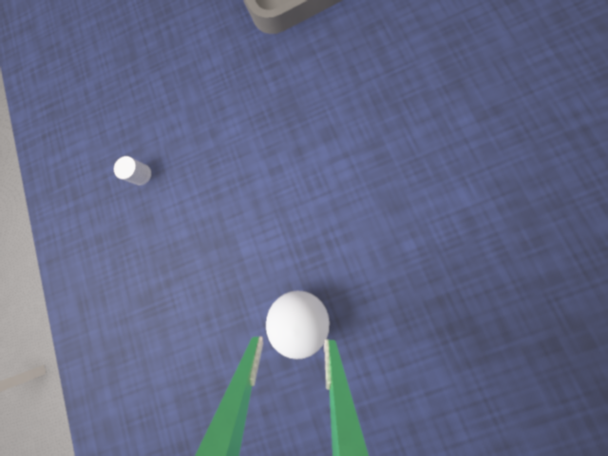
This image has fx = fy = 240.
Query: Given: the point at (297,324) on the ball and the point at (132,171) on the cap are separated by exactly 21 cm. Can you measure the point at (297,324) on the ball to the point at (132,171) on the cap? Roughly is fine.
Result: 21 cm
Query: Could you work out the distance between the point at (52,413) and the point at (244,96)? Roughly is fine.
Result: 190 cm
